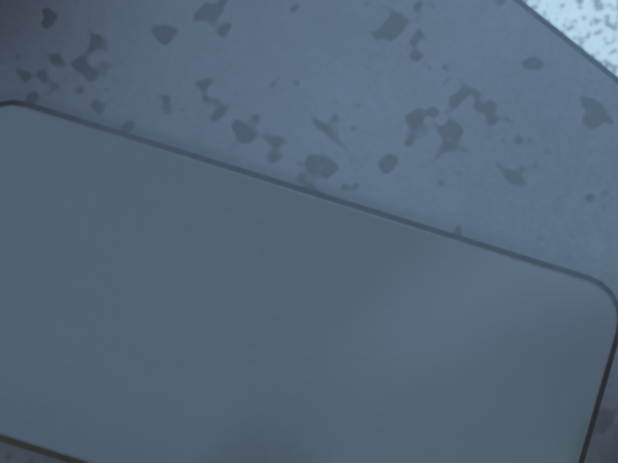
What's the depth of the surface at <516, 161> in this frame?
34.5 centimetres.

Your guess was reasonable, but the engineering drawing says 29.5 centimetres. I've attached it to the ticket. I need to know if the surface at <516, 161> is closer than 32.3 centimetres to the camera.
Yes.

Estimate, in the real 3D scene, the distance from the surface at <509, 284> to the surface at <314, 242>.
3.8 centimetres.

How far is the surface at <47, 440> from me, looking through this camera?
28.1 centimetres.

